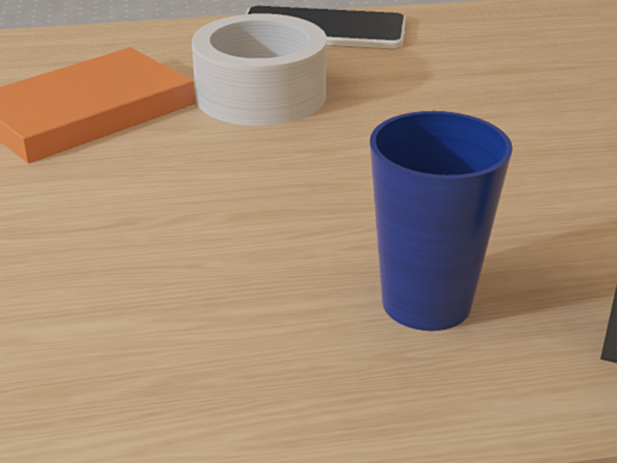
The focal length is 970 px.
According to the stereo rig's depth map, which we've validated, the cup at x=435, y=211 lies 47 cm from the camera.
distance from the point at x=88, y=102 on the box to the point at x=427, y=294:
32 cm
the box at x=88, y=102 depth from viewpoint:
70 cm
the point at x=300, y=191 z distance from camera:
64 cm
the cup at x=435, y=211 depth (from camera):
47 cm
